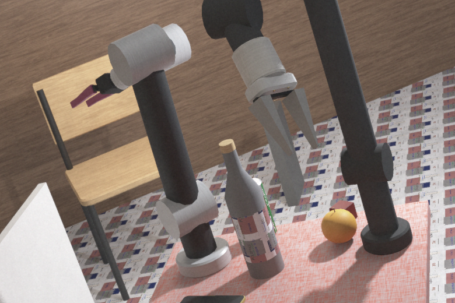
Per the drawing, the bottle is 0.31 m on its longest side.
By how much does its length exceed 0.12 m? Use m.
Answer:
0.19 m
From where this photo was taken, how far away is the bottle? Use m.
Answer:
2.05 m
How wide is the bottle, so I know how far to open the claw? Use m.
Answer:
0.08 m
